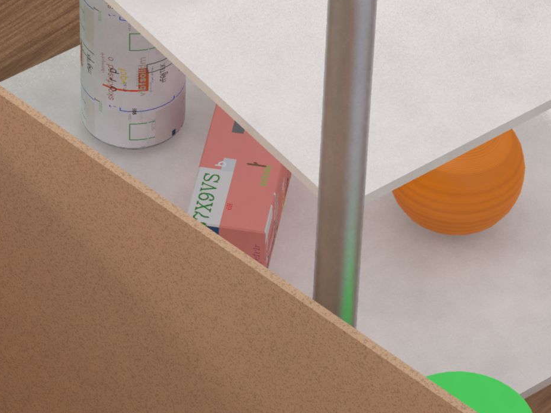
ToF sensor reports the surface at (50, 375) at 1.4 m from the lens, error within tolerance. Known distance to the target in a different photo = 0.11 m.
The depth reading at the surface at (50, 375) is 1.4 m.
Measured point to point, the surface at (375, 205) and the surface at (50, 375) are 0.21 m apart.
